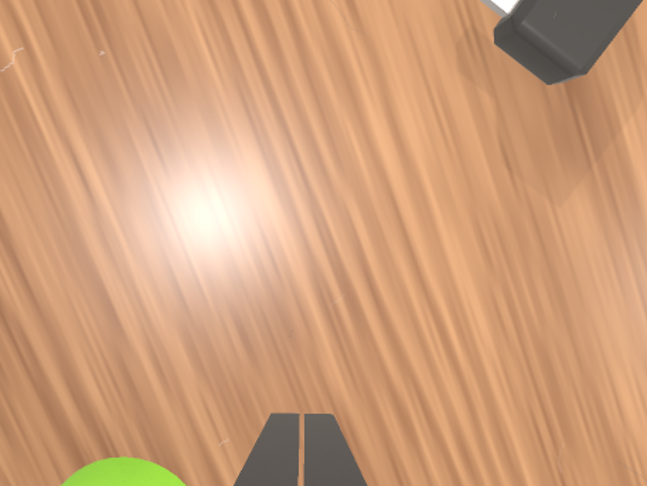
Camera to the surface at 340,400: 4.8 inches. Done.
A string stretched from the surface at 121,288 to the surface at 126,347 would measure 0.5 inches.
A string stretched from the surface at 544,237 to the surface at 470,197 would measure 0.7 inches.
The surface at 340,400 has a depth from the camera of 4.8 inches.
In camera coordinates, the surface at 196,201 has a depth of 4.5 inches.
